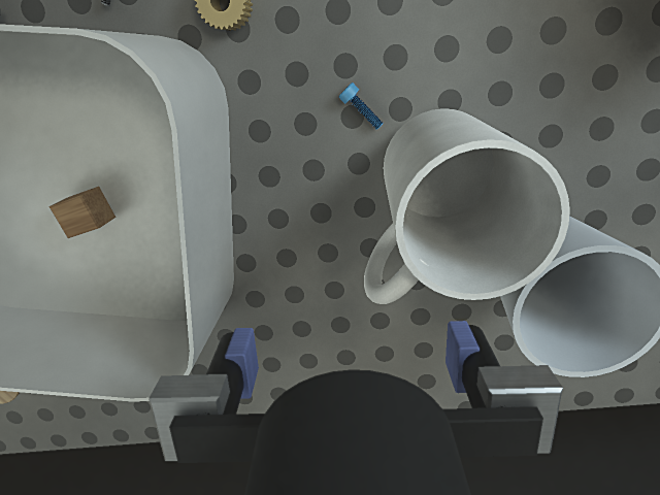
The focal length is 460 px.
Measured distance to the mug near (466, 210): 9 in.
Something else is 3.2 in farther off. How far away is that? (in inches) 12.2 in
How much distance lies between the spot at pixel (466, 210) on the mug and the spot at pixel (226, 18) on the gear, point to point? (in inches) 5.6 in
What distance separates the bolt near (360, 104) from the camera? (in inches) 8.4 in
